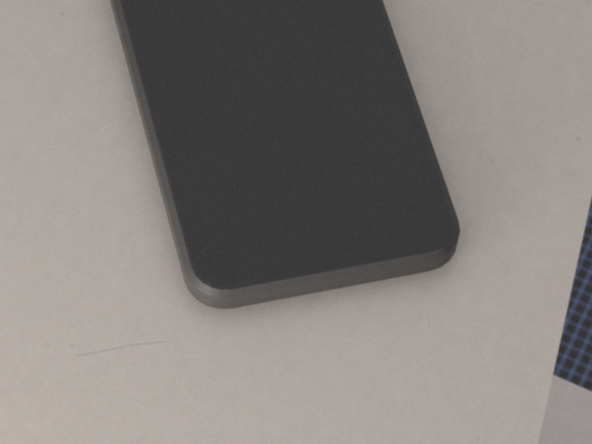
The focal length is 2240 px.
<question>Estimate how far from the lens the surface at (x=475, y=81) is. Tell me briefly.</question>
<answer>57.7 centimetres from the camera.</answer>
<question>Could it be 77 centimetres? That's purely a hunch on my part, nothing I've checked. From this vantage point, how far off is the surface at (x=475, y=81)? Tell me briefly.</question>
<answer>Estimated at 57.7 centimetres.</answer>
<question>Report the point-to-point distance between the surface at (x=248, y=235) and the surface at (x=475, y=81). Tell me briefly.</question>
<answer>I'd say 8 centimetres.</answer>
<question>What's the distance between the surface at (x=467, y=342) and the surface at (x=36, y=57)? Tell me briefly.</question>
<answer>About 13.4 centimetres apart.</answer>
